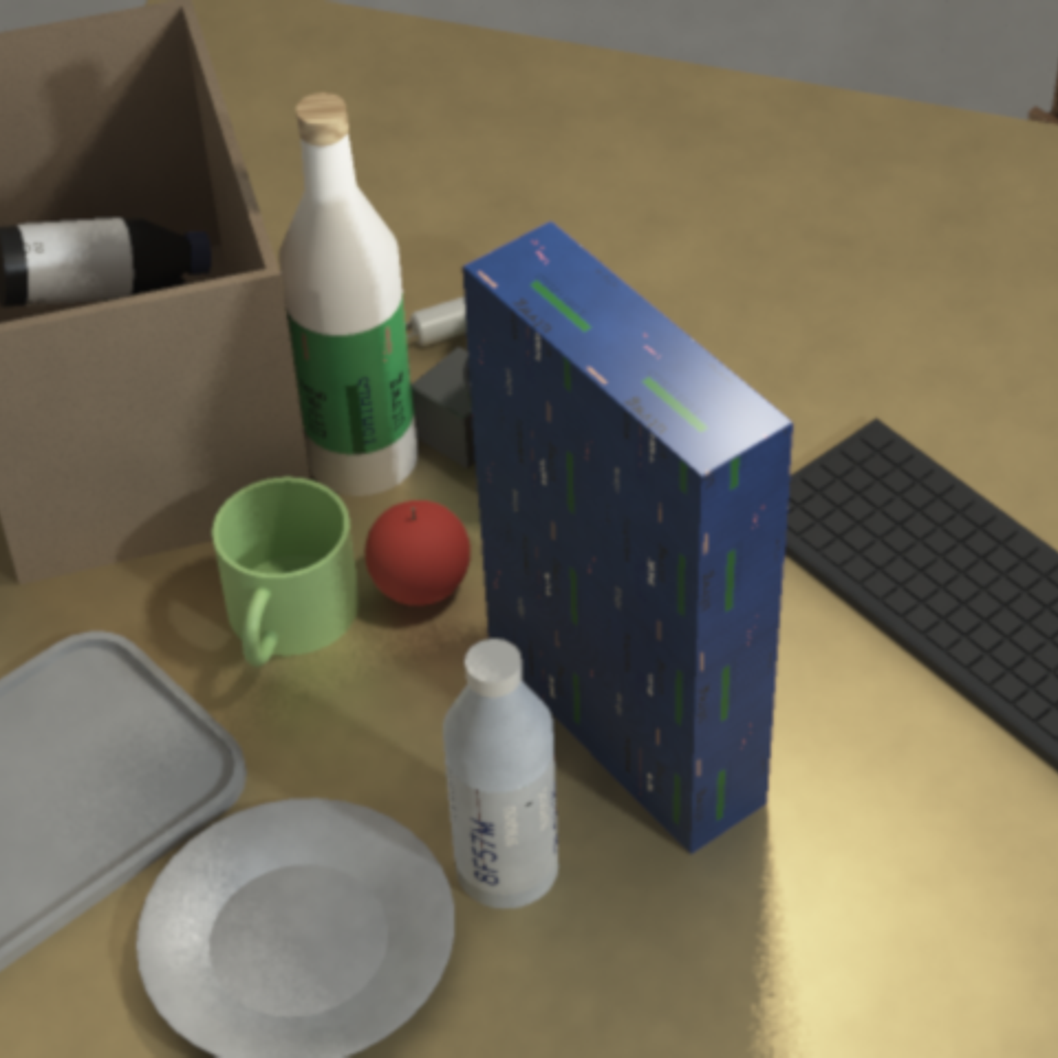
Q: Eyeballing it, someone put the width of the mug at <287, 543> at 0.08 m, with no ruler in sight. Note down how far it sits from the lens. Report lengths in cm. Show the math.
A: Actual span ≈ 8.4 cm
Edges: (221, 580), (353, 555)
Apparent span = √((353 − 221)² + (580 − 555)²) = 134 px
Focal length ≈ 2430 px
Distance = focal length × actual span / apparent span = 2430 × 8.4 / 134 = 152.3 cm
